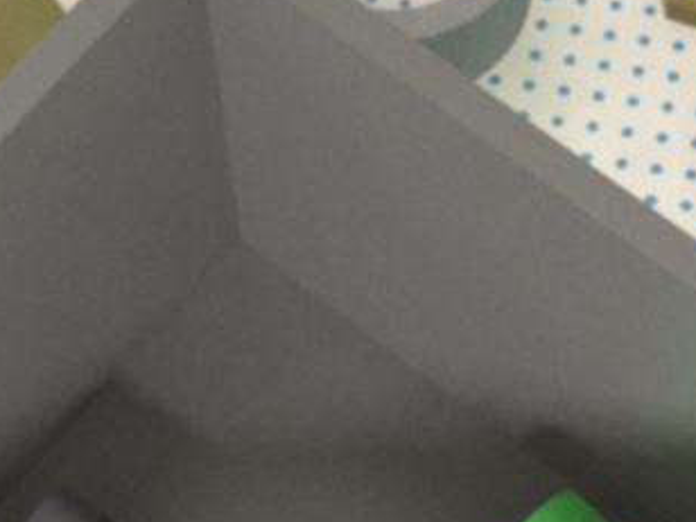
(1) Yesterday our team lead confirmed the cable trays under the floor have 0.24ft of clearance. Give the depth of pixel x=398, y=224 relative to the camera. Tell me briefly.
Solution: Estimated at 4ft.
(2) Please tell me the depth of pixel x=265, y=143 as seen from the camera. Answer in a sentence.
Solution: The depth is 4ft.
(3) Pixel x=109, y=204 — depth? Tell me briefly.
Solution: Maybe 4ft.
